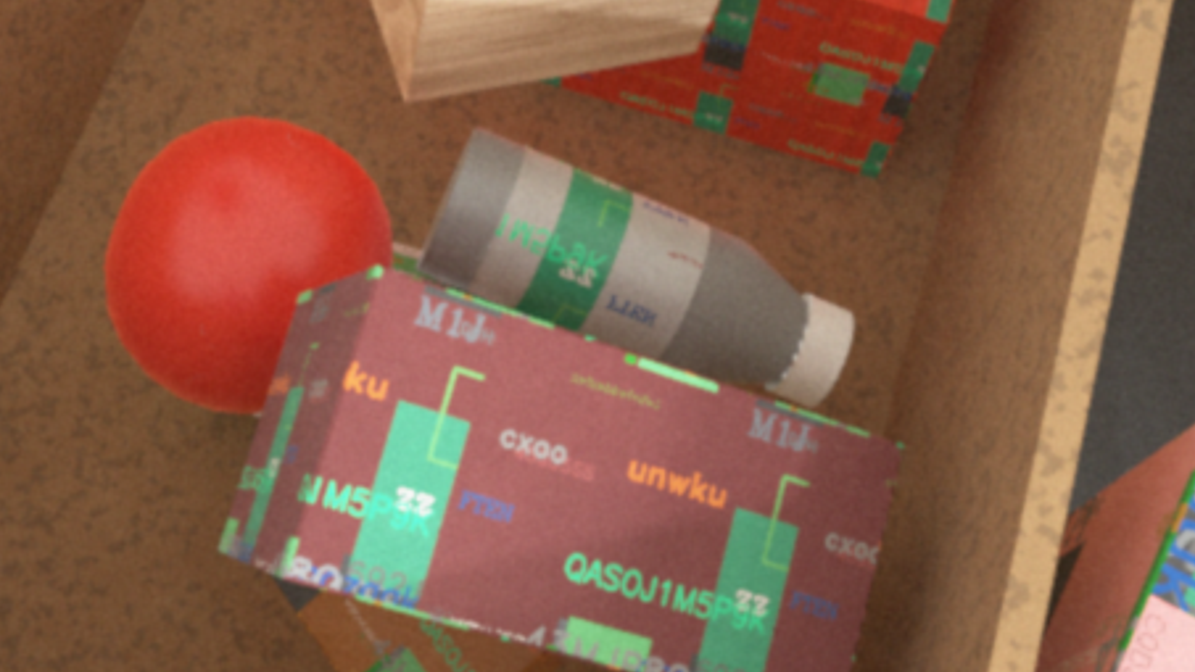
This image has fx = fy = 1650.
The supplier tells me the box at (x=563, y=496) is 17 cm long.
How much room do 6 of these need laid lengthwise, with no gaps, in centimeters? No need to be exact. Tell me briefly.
Going by the figure you gave, it's 102 cm.

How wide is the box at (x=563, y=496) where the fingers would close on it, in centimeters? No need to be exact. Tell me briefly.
The width across the box at (x=563, y=496) works out to 7 cm.

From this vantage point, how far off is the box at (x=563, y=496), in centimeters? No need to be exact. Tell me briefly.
Measured from the camera, the box at (x=563, y=496) is 40 cm away.

